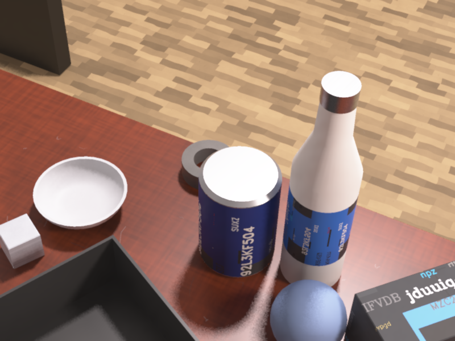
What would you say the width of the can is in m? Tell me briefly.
0.072 metres, roughly.
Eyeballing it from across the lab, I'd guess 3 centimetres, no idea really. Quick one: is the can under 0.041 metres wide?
No.
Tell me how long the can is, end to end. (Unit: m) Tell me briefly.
Approximately 0.125 metres.
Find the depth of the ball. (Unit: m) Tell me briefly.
It's roughly 0.658 metres from the lens.
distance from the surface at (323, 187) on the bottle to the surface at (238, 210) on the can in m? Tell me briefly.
I'd say 0.08 metres.
